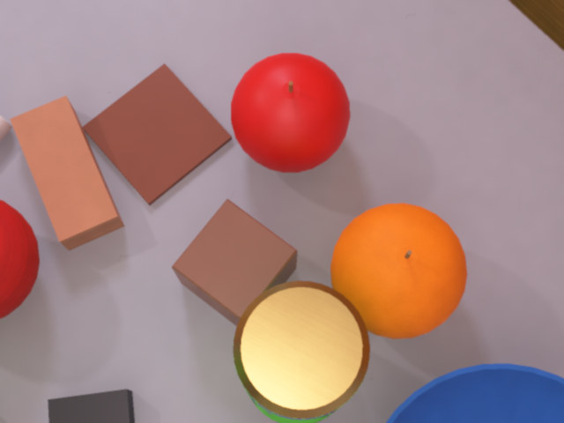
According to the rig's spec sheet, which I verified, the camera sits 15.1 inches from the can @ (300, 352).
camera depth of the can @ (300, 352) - 15.1 inches
